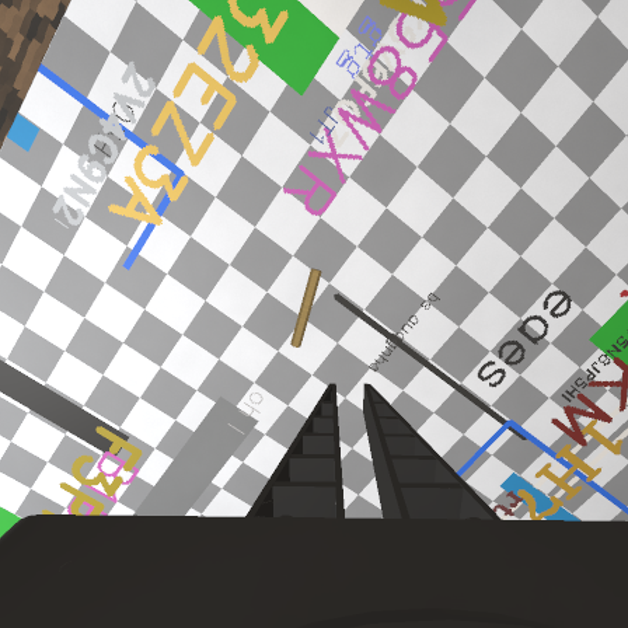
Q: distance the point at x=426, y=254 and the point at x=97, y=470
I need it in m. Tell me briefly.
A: From the point at x=426, y=254 to the point at x=97, y=470 it is 0.242 m.
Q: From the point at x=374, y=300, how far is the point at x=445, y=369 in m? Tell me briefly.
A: The straight-line distance between the point at x=374, y=300 and the point at x=445, y=369 is 0.06 m.
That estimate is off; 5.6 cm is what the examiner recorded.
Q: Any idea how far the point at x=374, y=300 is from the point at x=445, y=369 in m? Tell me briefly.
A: Straight-line distance, the point at x=374, y=300 to the point at x=445, y=369: 0.056 m.
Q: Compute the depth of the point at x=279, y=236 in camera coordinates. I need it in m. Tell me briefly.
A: In camera coordinates, the point at x=279, y=236 has a depth of 0.172 m.
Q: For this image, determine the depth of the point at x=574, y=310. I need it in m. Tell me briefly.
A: The range from the camera to the point at x=574, y=310 is 0.175 m.
